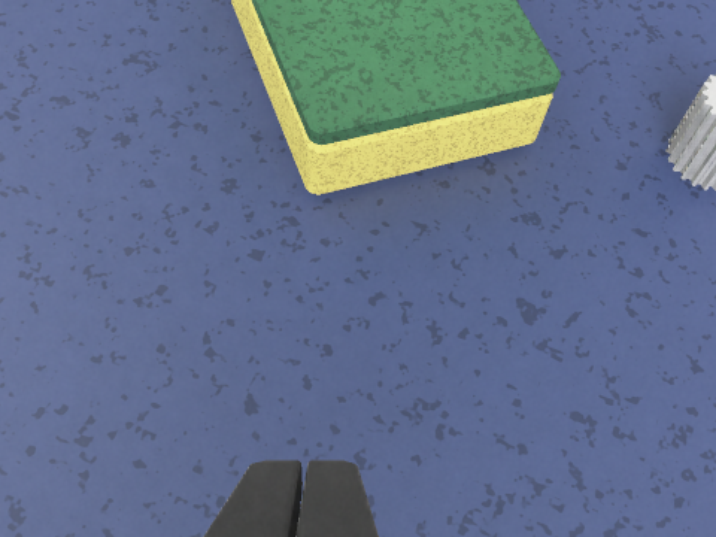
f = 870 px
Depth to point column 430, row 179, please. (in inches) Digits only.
8.7
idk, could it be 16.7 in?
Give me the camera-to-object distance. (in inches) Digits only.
8.7
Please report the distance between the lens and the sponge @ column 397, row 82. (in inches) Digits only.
7.9
